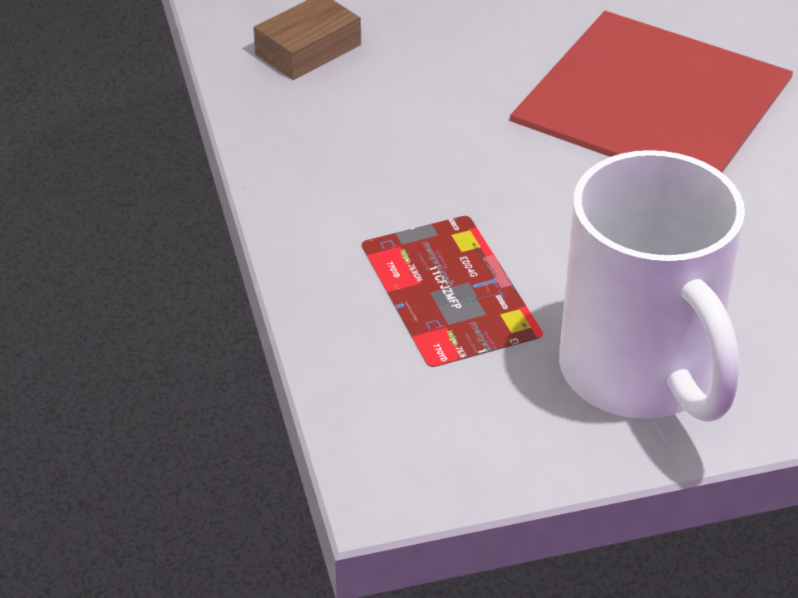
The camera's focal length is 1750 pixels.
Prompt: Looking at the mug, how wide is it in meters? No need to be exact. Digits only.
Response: 0.06

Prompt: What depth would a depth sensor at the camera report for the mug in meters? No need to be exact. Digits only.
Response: 0.67

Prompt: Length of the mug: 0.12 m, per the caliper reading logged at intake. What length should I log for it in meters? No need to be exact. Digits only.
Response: 0.12

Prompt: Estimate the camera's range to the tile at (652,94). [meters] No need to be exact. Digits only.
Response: 0.96

